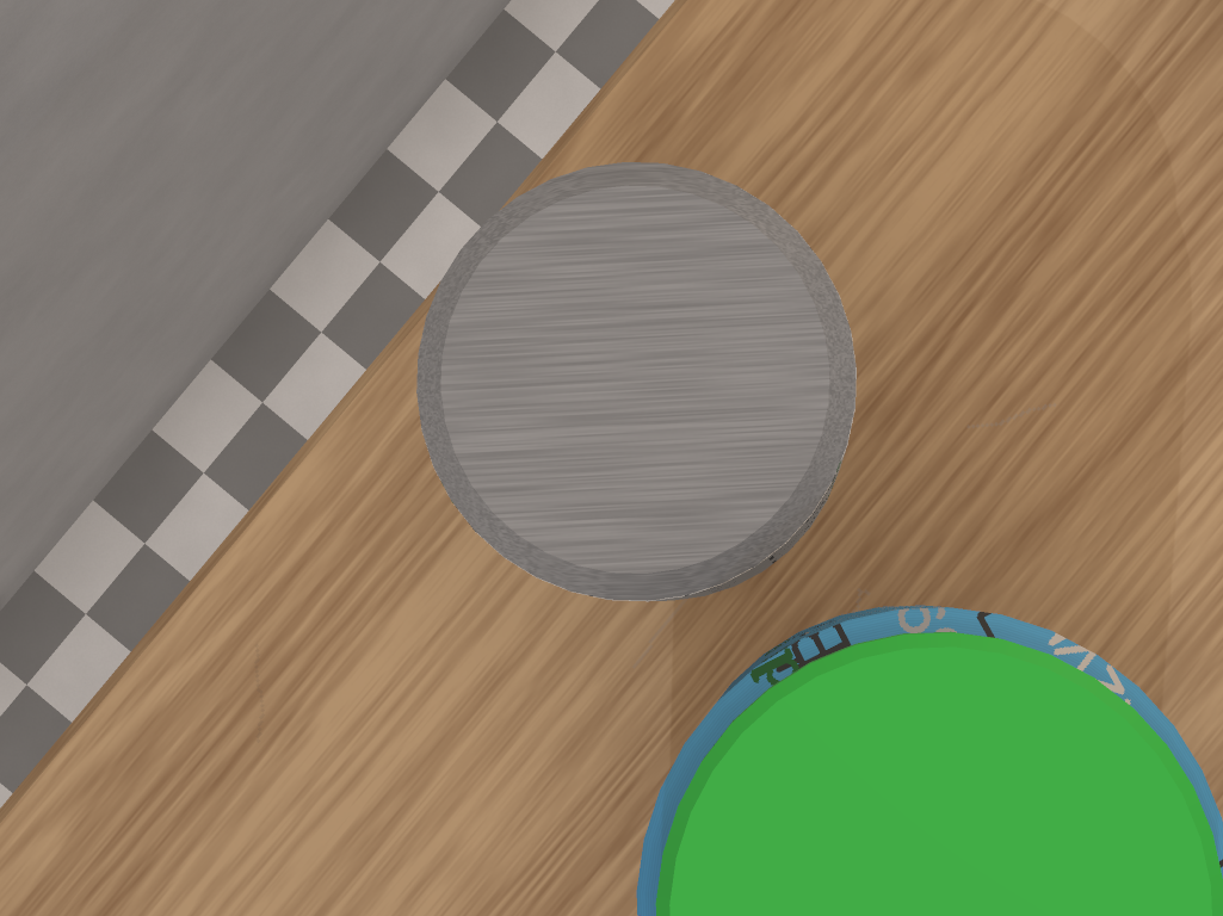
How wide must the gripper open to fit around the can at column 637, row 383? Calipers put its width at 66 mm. 66 mm
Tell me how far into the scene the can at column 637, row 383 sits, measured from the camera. 563 mm
